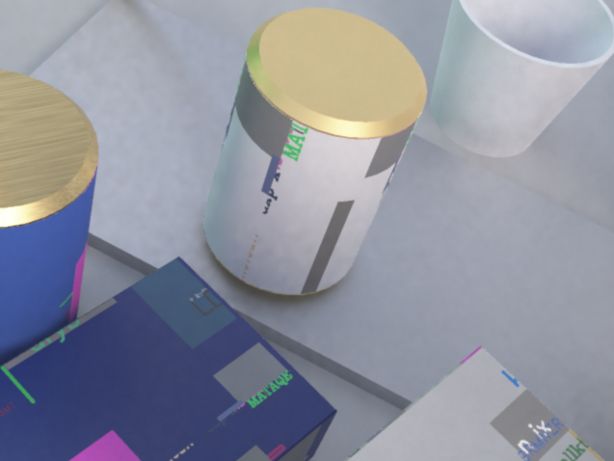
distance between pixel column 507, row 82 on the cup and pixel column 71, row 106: 244 mm
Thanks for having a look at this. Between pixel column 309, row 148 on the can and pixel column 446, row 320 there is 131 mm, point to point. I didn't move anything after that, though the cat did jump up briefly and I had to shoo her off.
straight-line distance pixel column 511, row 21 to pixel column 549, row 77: 83 mm
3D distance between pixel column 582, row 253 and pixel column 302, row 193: 189 mm
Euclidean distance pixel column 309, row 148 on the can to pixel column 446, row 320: 131 mm
